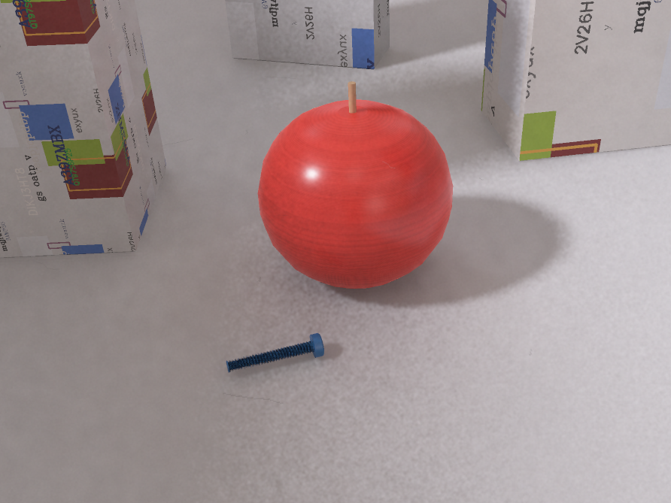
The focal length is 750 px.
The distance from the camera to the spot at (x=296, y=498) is 0.199 m.
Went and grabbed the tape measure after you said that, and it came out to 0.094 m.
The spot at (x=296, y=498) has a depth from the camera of 0.094 m.
